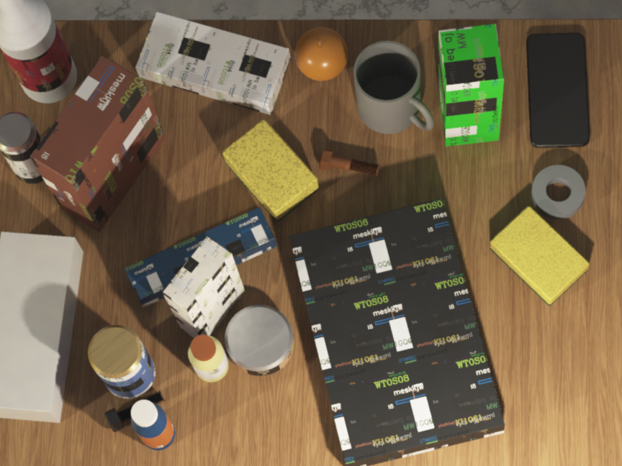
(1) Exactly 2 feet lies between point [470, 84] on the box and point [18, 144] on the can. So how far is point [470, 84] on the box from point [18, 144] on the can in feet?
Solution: 2 feet
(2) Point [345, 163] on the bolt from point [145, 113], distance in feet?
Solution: 1 foot
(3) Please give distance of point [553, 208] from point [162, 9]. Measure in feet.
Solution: 5 feet
